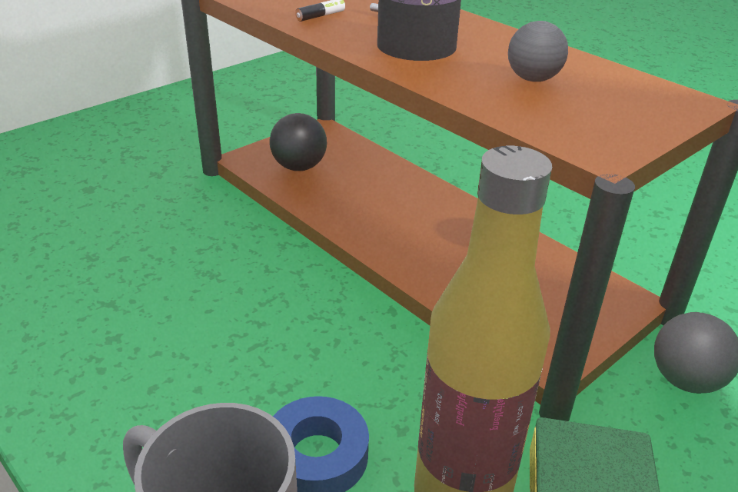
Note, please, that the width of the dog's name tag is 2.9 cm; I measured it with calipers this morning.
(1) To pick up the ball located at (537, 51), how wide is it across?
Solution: Around 3.9 cm
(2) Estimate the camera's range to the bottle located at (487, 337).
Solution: Around 33.8 cm
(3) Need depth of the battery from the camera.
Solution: Around 58.6 cm
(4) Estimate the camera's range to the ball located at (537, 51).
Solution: Around 46.9 cm
